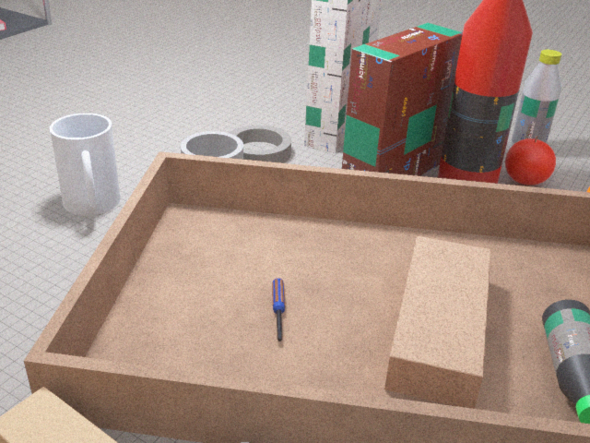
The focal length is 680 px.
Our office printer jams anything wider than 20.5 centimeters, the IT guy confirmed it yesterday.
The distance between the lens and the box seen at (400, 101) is 91.3 centimeters.
